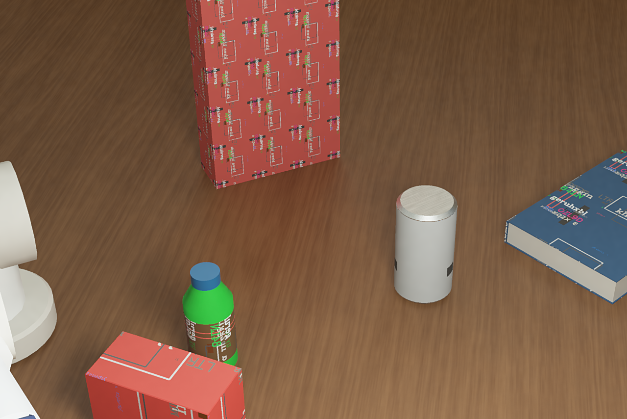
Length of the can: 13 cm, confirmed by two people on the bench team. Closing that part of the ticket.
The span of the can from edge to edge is 6 cm.
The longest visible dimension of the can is 13 cm.
